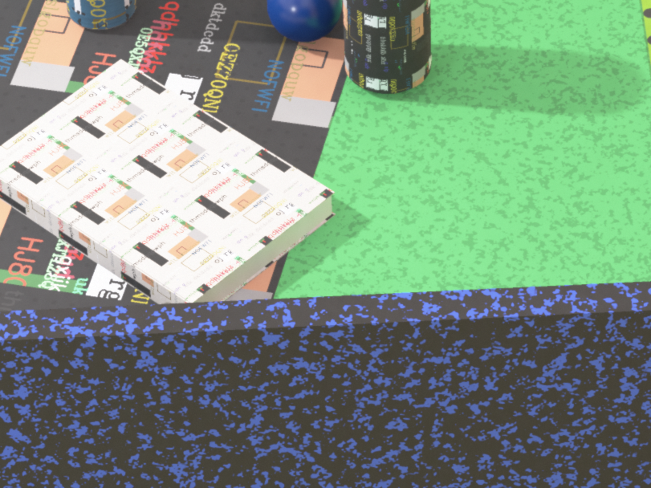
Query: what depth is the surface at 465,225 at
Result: about 2.77 m
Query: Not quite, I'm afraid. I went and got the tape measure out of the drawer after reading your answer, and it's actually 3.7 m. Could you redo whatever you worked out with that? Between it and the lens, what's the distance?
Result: 3.7 m
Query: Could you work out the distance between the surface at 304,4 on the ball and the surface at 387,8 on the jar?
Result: about 0.13 m
